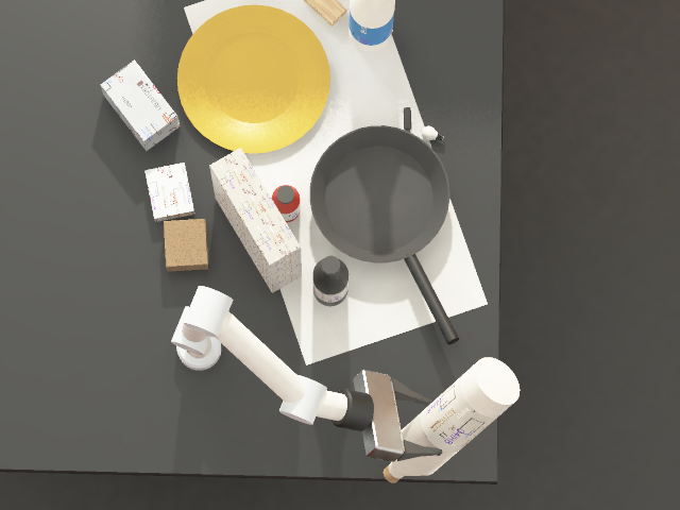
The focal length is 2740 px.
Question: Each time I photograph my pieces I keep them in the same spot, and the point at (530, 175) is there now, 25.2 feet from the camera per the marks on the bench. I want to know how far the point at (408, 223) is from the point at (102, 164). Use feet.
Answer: ~2.5 feet

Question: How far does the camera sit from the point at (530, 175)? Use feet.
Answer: 25.2 feet

